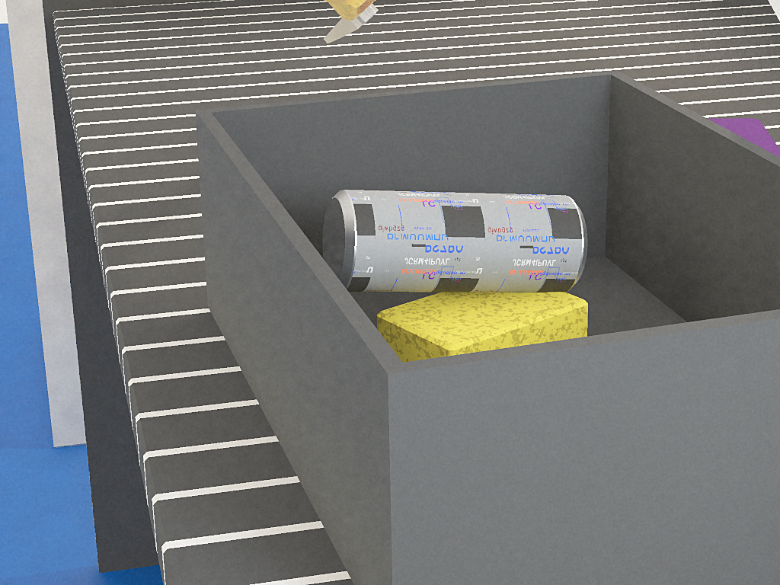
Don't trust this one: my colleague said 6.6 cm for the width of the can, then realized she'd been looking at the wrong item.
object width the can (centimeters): 5.2
